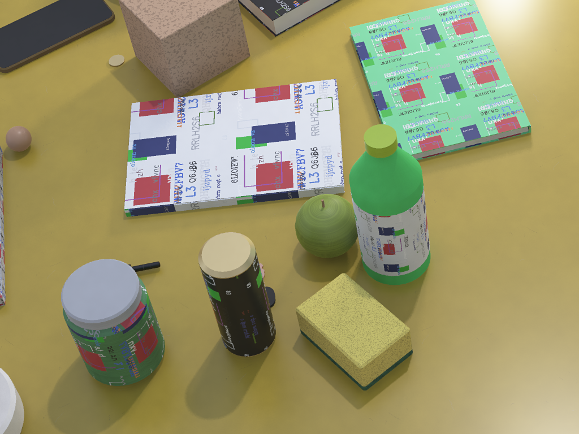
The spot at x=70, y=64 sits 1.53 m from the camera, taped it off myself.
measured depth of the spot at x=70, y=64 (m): 1.53
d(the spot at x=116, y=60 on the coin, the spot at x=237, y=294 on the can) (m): 0.45
